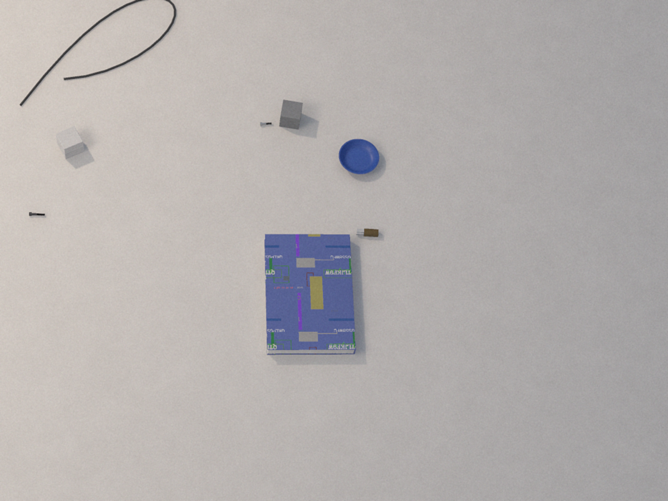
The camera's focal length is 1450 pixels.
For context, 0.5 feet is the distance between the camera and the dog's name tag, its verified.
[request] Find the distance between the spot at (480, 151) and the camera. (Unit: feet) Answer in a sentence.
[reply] The z-distance from the camera to the spot at (480, 151) is 9.9 feet.
